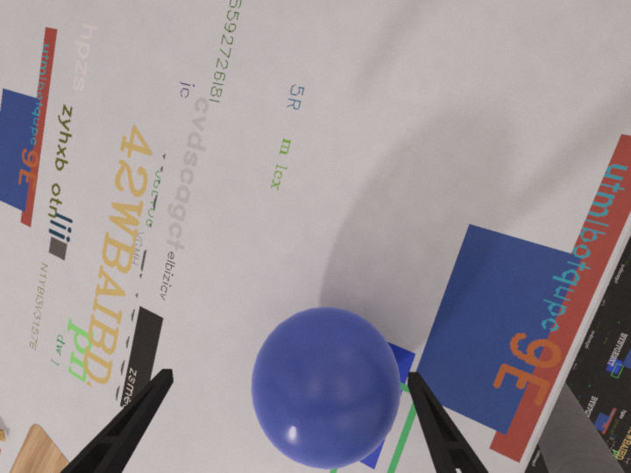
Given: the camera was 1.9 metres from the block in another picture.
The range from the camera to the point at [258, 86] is 0.17 metres.
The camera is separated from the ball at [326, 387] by 0.11 metres.
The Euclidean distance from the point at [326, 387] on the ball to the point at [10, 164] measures 0.269 metres.
